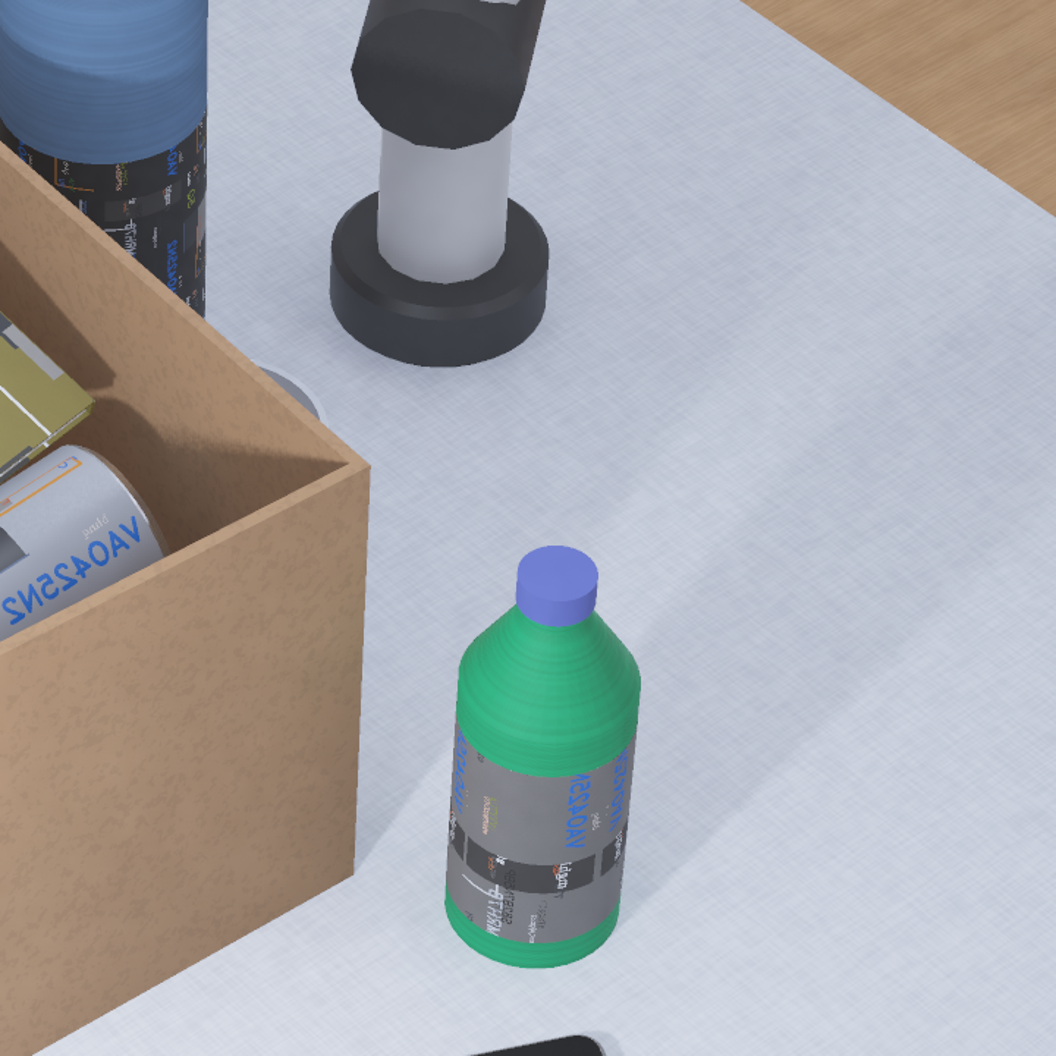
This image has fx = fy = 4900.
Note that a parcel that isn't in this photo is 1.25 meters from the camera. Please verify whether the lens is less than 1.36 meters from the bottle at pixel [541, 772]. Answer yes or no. No
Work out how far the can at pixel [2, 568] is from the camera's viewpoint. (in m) Approx. 1.84 meters
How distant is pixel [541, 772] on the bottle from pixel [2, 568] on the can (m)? Approx. 0.22 meters
